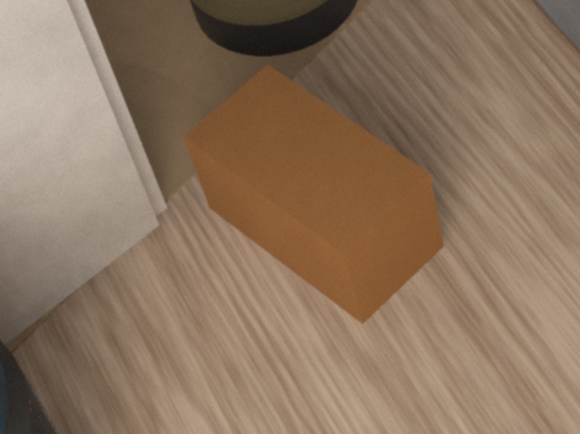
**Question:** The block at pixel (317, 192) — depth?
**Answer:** 17.9 inches

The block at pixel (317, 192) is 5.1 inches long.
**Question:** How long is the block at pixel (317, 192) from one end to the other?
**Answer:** 5.1 inches

